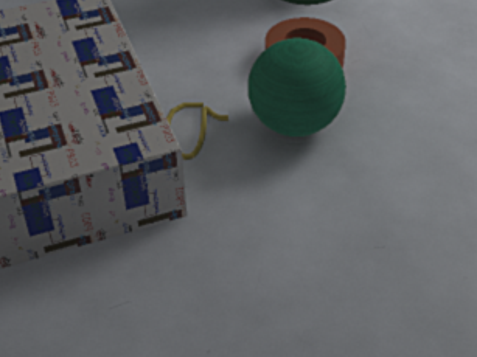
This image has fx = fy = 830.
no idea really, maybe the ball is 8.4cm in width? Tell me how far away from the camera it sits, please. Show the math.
Physical size ≈ 6.4 cm
Opposite edges: (247, 87), (345, 87)
Size in the image = 345 - 247 = 98 px
Depth = focal length * physical size / size in the image = 830 * 6.4 / 98 = 54.2 cm
